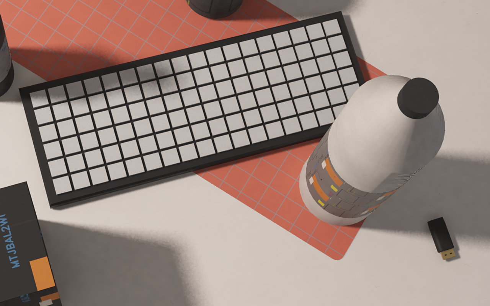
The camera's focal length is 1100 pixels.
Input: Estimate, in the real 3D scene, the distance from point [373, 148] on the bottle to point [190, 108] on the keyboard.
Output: Around 28.6 cm
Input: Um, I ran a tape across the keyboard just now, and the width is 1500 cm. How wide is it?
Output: That 1500 cm doesn't fit this picture. I'd estimate 13.1 cm.
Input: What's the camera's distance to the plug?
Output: Around 115.7 cm
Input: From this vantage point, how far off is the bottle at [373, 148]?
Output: Around 92.2 cm
